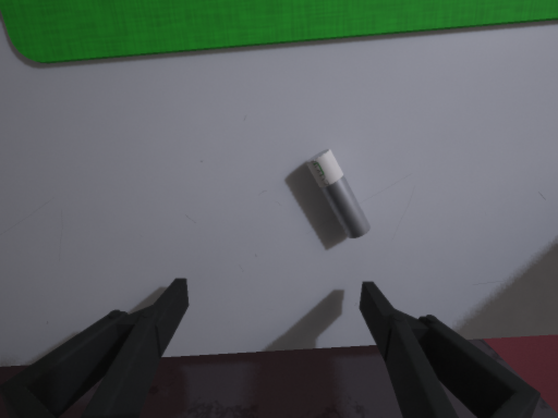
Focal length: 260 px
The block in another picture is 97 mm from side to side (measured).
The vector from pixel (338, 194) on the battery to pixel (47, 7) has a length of 166 mm.
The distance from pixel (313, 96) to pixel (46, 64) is 137 mm.
